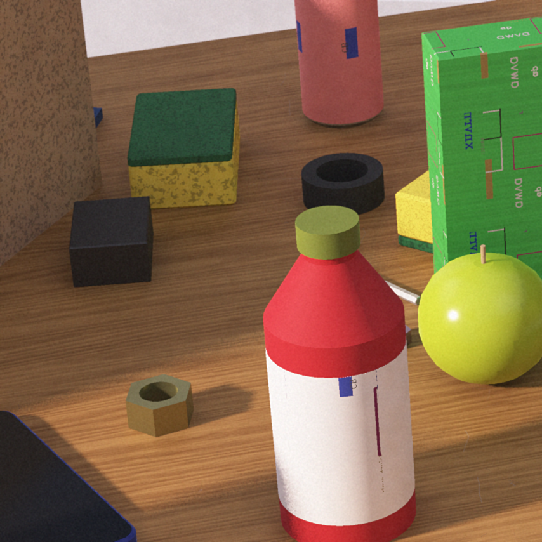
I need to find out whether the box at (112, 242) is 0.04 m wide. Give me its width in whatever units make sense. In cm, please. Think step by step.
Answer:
Depth ~ 155.6 cm
Endpoints: (69, 244), (153, 238)
Size in the image = sqrt((153 - 69)**2 + (244 - 238)**2) = 84 px
Focal length ~ 2680 px
Physical size = depth * size in the image / focal length = 155.6 * 84 / 2680 = 4.9 cm
